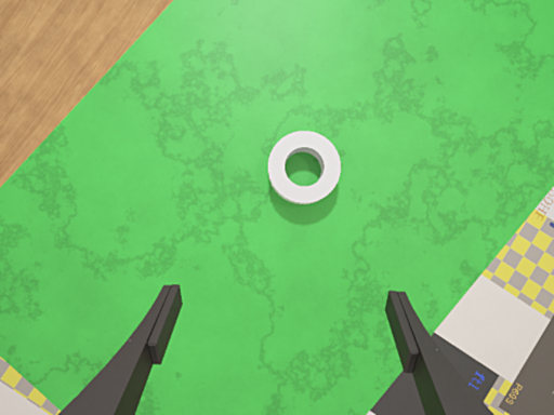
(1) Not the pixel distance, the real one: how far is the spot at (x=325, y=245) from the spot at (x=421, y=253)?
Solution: ~8.1 centimetres
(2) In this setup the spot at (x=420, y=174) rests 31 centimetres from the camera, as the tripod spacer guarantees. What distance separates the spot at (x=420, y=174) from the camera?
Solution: 31 centimetres
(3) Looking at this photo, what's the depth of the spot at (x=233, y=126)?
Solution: ~31 centimetres
